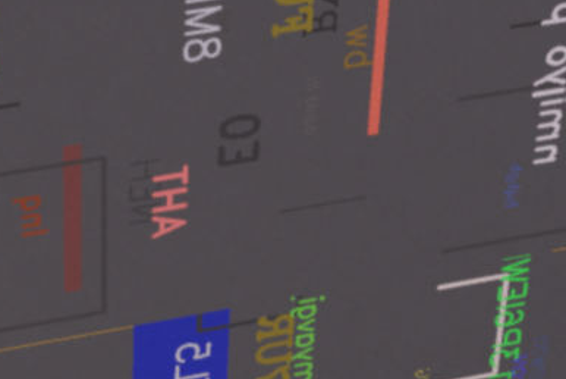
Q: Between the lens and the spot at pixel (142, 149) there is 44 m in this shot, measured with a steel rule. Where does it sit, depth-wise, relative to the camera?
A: Roughly 44.4 centimeters. The 44 m figure must have the wrong number or unit.
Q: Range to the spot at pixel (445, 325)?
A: Roughly 49 centimeters.
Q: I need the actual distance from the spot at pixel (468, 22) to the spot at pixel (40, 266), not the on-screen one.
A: The distance is about 7.8 centimeters.
